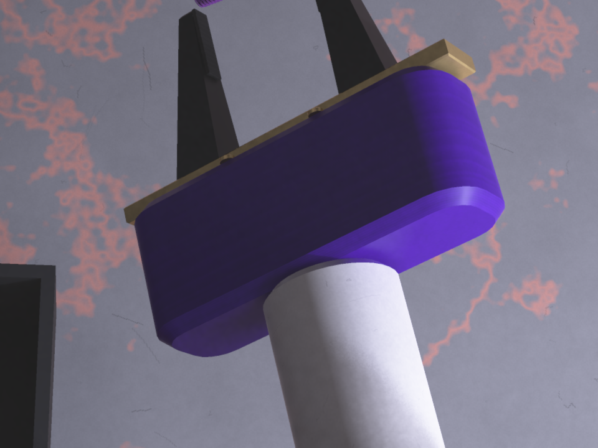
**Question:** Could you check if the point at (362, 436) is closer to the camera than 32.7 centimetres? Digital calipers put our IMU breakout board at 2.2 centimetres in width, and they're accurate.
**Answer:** No.

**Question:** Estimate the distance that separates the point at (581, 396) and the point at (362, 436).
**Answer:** About 31.1 centimetres.

